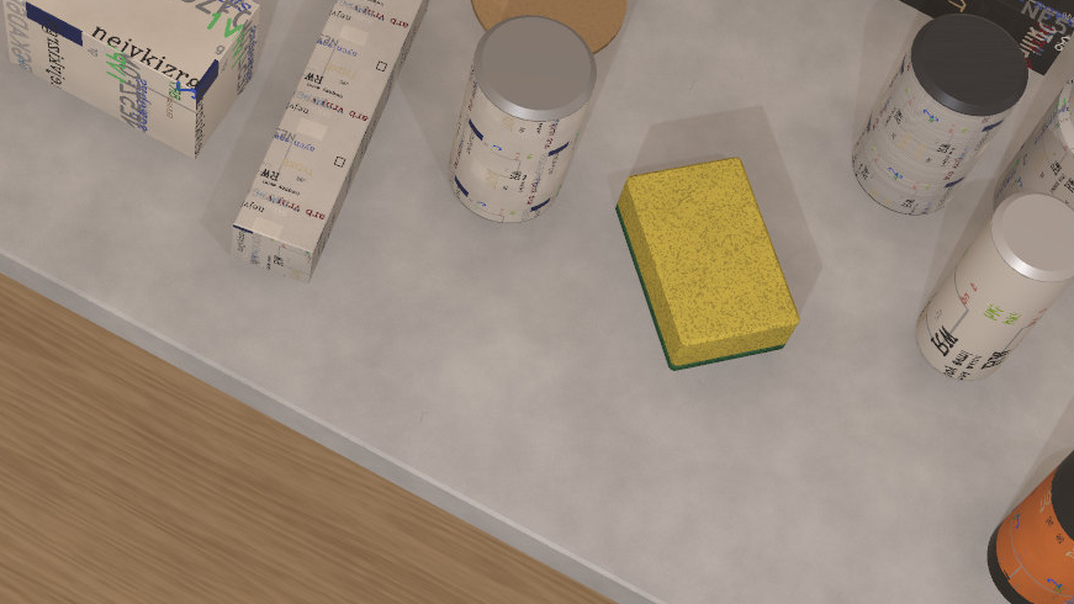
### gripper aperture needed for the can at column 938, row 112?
I'd say 64 mm.

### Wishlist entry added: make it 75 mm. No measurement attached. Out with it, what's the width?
64 mm or so.

